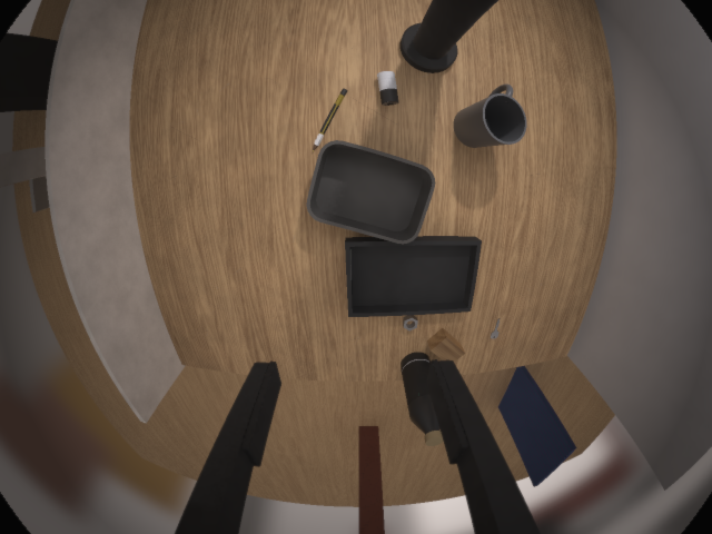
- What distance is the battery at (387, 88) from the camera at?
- 12.3 inches.
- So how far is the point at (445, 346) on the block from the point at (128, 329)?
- 24.9 inches.
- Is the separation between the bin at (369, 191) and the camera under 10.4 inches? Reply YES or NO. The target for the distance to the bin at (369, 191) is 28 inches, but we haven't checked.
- NO.
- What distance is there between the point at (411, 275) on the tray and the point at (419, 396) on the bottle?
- 8.3 inches.
